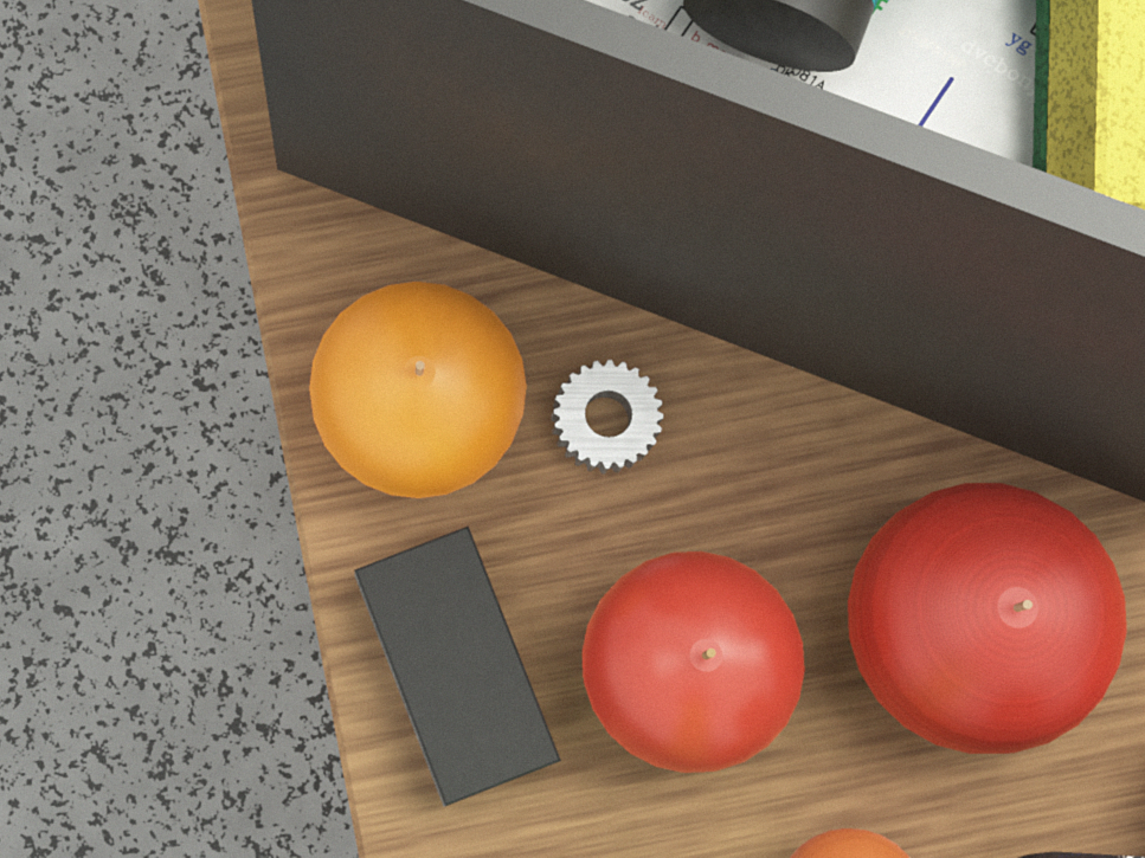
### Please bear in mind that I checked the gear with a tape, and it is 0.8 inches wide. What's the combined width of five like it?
That would be 4 inches.

